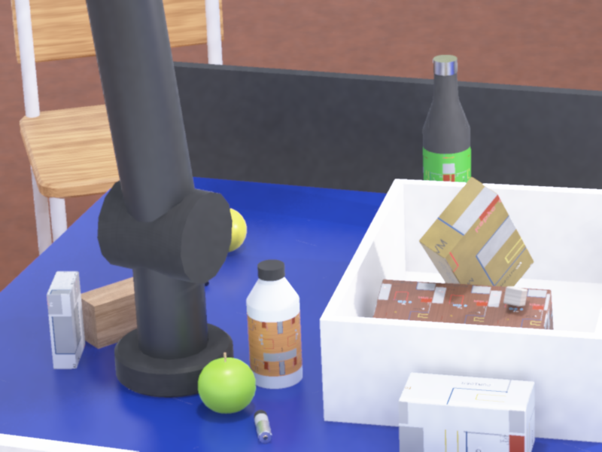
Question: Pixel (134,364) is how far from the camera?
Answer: Estimated at 2.42 m.

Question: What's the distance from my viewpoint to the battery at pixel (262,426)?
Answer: Looks like 2.31 m.

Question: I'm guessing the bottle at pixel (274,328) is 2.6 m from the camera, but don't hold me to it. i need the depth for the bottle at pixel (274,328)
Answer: About 2.4 m.

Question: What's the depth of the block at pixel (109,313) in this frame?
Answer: Close to 2.53 m.

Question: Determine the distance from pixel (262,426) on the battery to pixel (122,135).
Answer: 0.34 m

